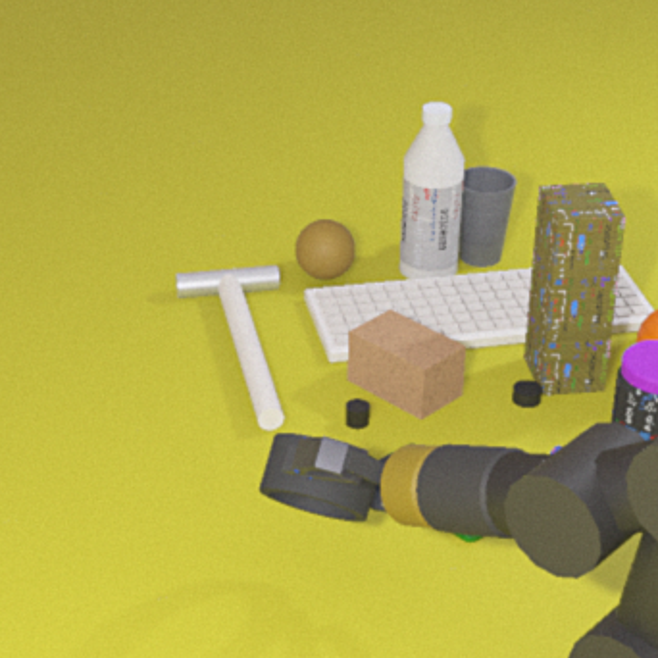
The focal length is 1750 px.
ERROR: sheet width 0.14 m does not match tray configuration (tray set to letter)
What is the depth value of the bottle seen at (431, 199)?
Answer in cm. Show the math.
Real size ≈ 19.8 cm
Opposite edges: (428, 278), (436, 102)
Apparent size = √((436 − 428)² + (278 − 102)²) = 176 px
Depth = focal length × real size ÷ apparent size = 1750 × 19.8 ÷ 176 = 196.9 cm
